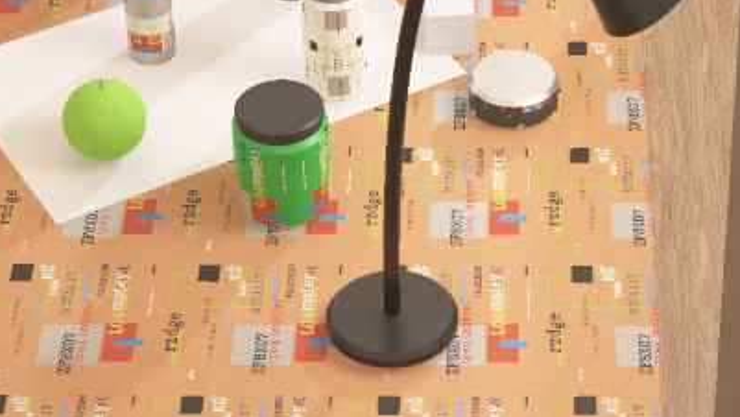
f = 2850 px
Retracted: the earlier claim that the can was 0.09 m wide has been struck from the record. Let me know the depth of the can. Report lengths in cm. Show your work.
Physical span ≈ 8.3 cm
Opposite edges: (469, 89), (558, 89)
Span in pixels = 558 − 469 = 89 px
Depth = focal length × physical span / span in pixels = 2850 × 8.3 / 89 = 265.8 cm
